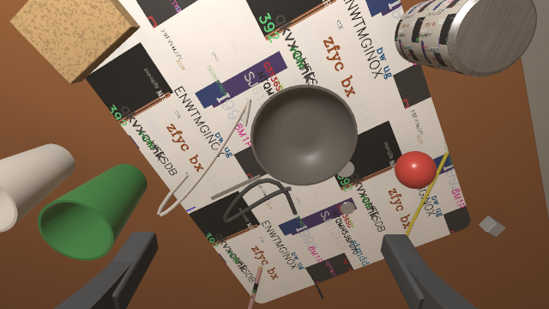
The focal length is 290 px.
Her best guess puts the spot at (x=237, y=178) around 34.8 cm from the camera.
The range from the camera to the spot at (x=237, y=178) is 41 cm.
